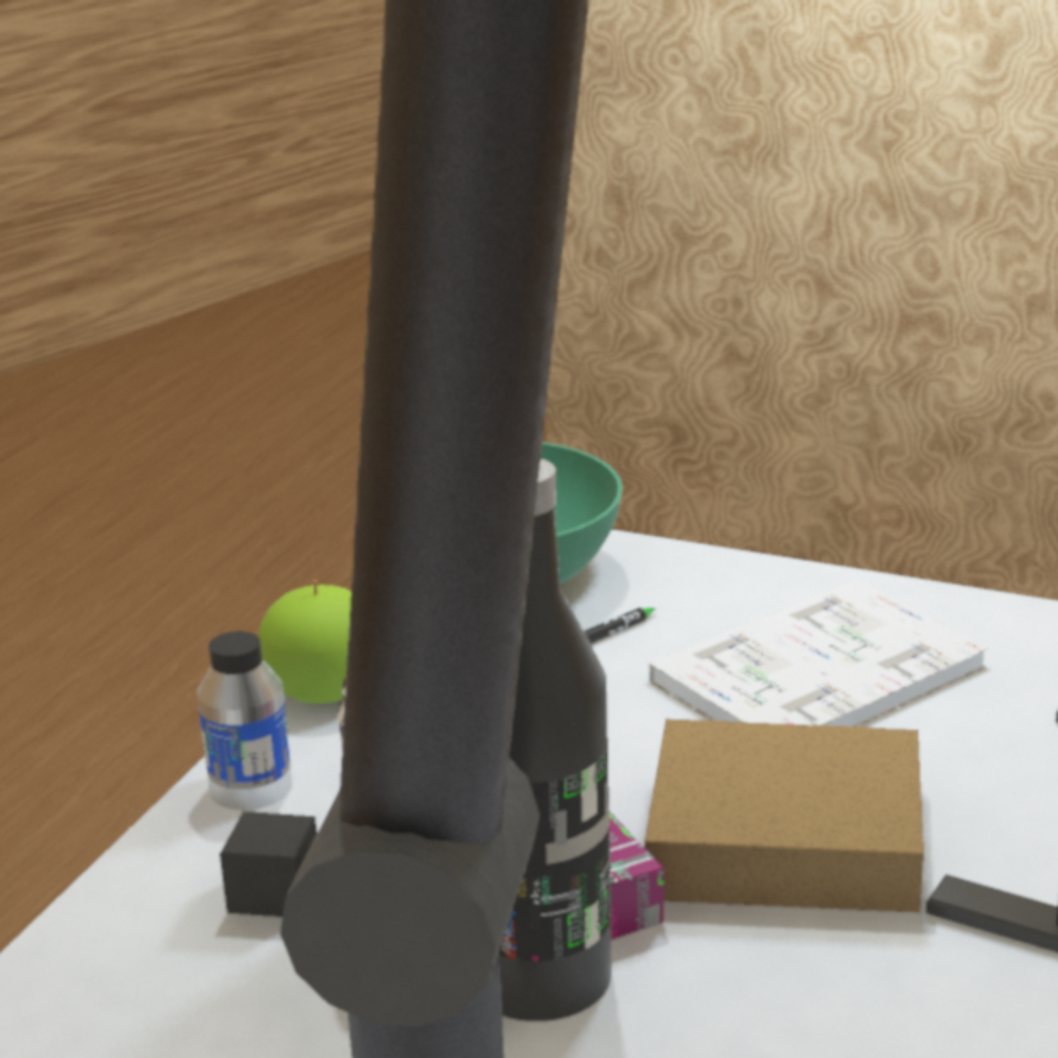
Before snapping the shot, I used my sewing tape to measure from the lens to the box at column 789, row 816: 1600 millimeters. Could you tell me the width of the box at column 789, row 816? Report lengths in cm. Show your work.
Depth = 160.0 cm (as stated)
Endpoints: (649, 809), (920, 821)
Size in pixels = sqrt((920 - 649)^2 + (821 - 809)^2) = 271 px
Focal length: about 2020 px
Real size = depth * size in pixels / focal length = 160.0 * 271 / 2020 = 21.5 cm
